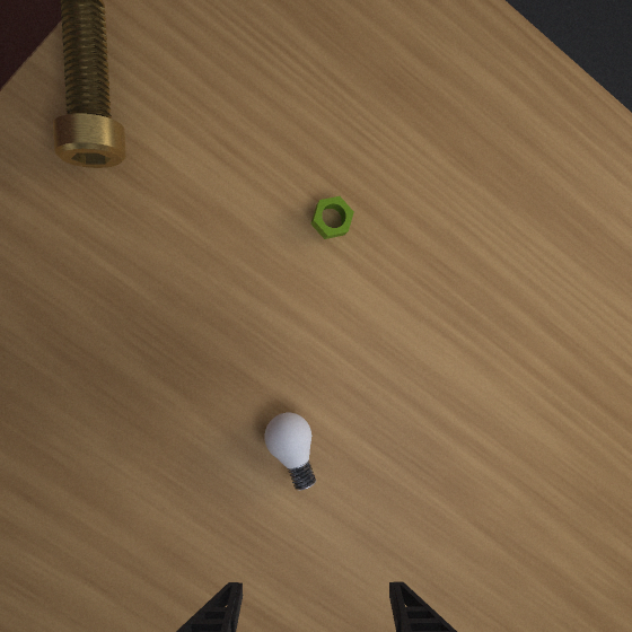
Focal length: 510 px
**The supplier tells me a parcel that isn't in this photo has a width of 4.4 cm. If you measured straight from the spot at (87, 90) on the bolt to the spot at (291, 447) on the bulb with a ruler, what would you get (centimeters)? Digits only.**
19

